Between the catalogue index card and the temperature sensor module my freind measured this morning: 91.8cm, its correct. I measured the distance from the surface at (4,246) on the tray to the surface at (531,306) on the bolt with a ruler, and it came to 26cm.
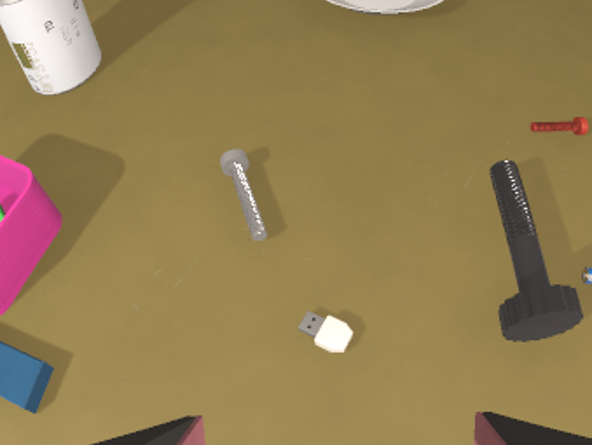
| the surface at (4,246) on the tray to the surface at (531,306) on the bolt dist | 26cm. |
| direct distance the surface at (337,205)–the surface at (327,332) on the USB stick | 7.7cm. |
